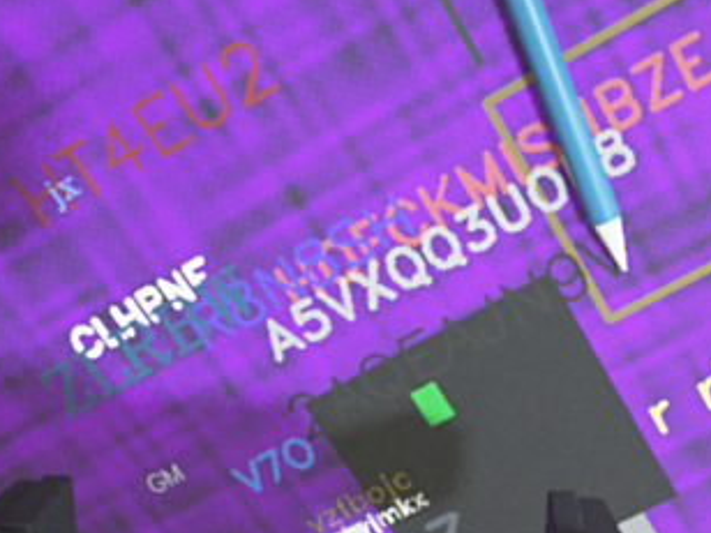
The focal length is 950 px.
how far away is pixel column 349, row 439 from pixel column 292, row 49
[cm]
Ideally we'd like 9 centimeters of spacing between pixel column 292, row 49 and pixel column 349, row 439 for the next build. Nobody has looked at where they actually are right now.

I get 10 centimeters.

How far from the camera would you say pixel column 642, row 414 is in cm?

The depth is 23 centimeters.

